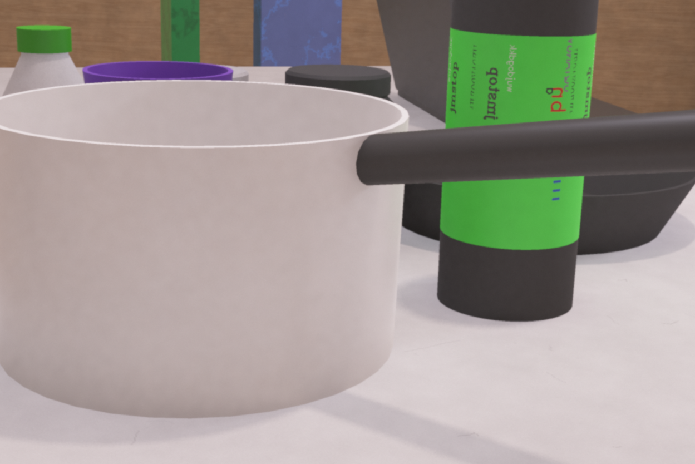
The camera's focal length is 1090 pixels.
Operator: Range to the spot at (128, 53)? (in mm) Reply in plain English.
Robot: Roughly 3730 mm.
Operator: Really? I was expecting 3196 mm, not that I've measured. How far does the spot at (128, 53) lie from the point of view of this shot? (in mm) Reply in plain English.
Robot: About 3730 mm.
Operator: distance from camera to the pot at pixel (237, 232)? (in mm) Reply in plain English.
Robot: 435 mm or so.
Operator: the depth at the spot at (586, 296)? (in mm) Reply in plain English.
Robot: 626 mm, roughly.
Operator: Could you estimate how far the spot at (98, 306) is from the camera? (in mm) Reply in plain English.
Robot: Its depth is about 445 mm.
